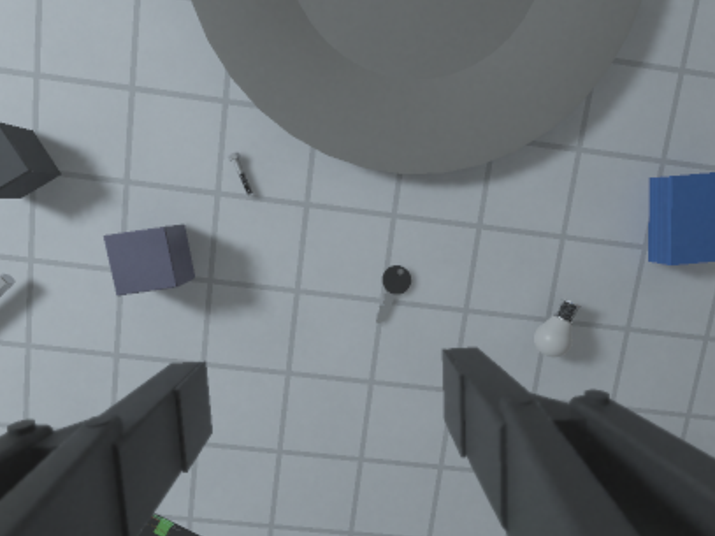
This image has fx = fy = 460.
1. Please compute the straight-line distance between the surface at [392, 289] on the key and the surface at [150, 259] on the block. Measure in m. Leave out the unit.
0.139
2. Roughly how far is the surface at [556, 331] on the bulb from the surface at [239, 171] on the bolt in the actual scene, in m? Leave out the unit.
0.21
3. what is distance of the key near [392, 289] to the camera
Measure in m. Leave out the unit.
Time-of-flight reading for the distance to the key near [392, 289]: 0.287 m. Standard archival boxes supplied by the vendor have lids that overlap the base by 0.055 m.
0.287
